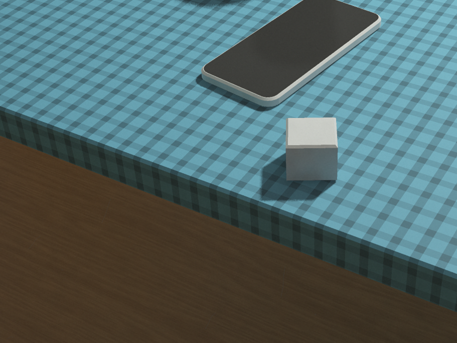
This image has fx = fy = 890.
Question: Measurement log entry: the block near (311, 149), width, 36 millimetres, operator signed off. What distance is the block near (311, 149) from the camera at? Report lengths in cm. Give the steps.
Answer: True size ~ 3.6 cm (from the question)
Opposite edges: (286, 149), (337, 148)
Apparent size = sqrt((337 - 286)**2 + (149 - 148)**2) = 51 px
Depth = focal length * true size / apparent size = 890 * 3.6 / 51 = 62.8 cm
